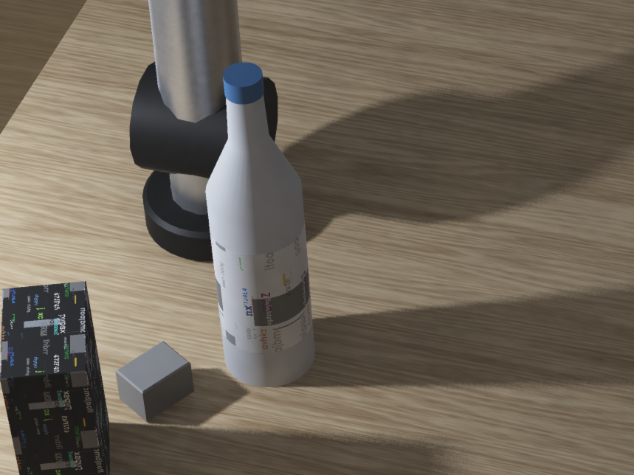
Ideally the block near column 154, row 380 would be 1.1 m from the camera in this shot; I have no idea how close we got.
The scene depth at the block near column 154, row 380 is 2 m.
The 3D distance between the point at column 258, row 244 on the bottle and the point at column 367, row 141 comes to 0.4 m.
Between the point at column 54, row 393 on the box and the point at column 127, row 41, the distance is 0.6 m.
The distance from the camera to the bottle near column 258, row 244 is 1.9 m.
